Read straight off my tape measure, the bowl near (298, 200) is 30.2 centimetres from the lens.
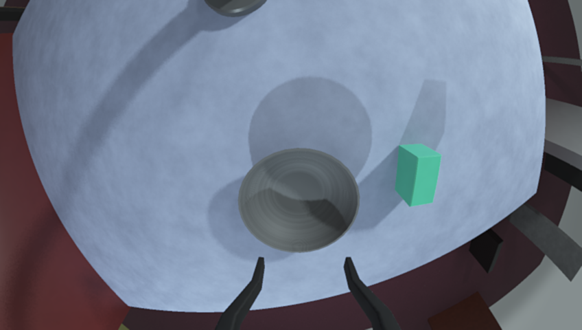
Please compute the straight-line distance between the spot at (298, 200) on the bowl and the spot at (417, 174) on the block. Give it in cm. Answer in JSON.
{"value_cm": 16.6}
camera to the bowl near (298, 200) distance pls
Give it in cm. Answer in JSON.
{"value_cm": 30.2}
